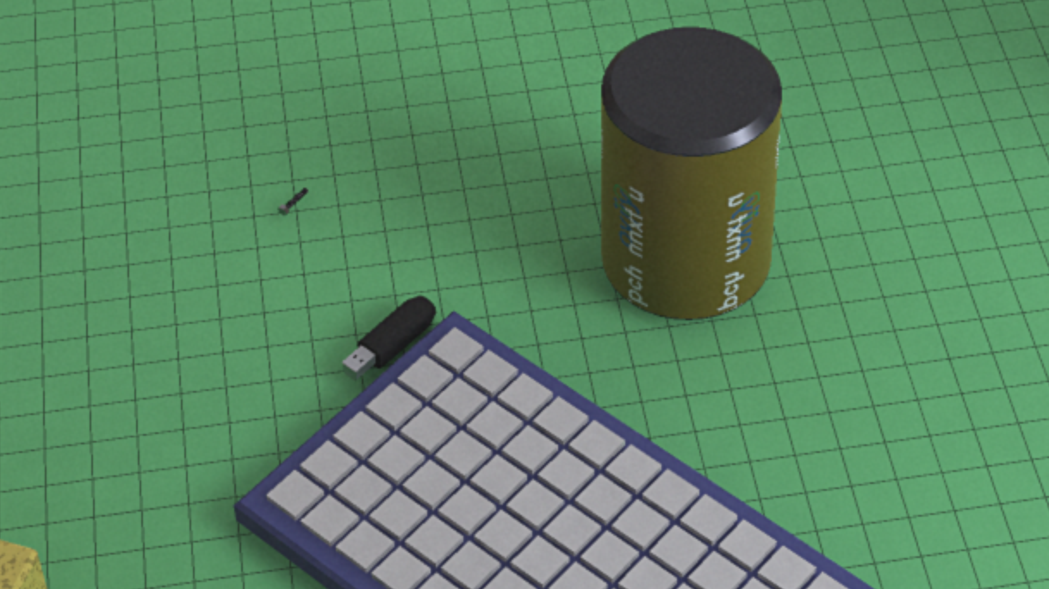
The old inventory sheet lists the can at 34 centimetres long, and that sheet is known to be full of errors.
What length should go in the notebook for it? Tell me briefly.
The overall length of the can works out to 12.5 centimetres.

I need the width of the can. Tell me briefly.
The can has a width of 7.2 centimetres.

